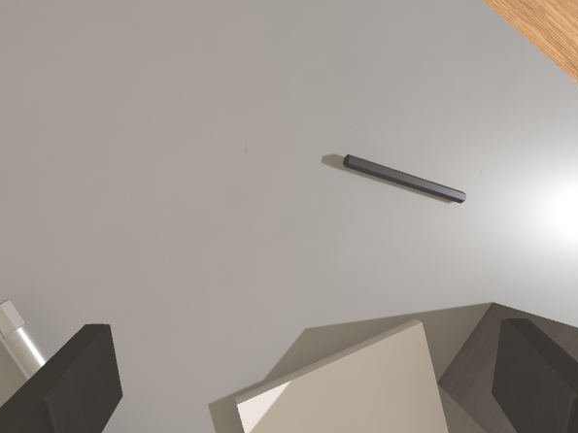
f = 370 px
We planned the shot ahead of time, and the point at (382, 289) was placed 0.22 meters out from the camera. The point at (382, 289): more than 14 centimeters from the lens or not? yep
